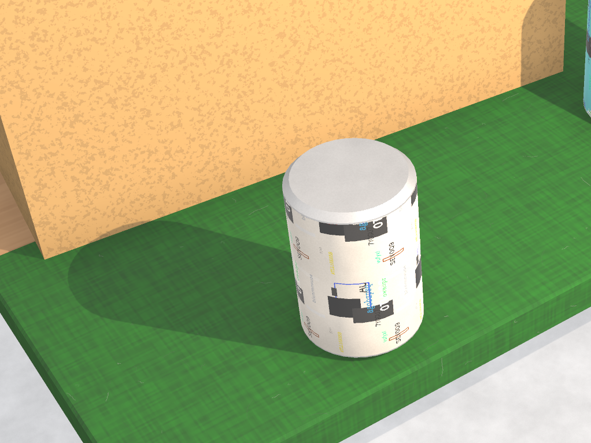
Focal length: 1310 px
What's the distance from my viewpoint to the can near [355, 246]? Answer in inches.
27.6
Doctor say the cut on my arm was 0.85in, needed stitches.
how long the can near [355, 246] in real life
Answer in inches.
5
